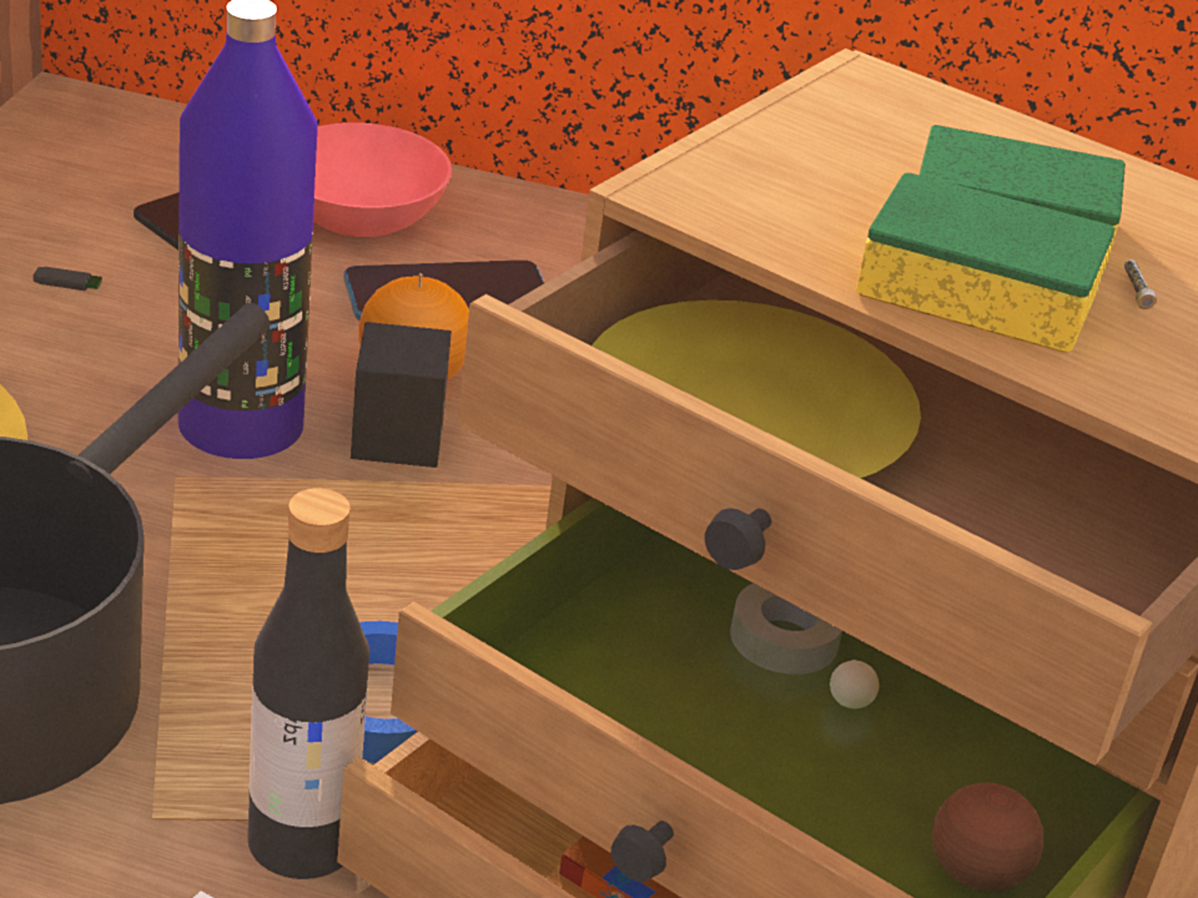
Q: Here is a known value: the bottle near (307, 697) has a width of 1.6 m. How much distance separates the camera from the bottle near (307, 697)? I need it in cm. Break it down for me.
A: 1.6 m can't be right, so I'll go by the picture.
Real span ~ 5.8 cm
Edges: (252, 681), (366, 686)
Span in the image = sqrt((366 - 252)**2 + (686 - 681)**2) = 114 px
Focal length ~ 2210 px
Distance from the camera = focal length * real span / span in the image = 2210 * 5.8 / 114 = 112.4 cm
